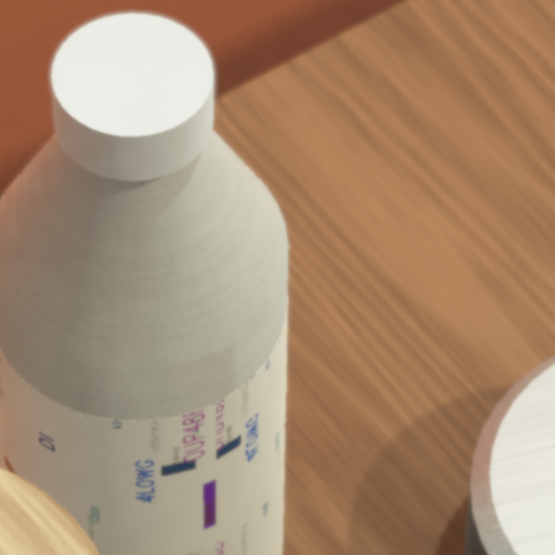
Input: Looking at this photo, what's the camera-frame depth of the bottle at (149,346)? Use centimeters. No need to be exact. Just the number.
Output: 81
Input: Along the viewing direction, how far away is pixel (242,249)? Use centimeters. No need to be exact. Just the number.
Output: 81
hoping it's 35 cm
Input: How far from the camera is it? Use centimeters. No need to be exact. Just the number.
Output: 81
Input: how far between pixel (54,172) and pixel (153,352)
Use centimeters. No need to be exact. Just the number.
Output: 4
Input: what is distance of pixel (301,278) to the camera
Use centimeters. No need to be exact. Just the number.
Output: 97
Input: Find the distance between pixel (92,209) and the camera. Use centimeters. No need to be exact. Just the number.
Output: 80
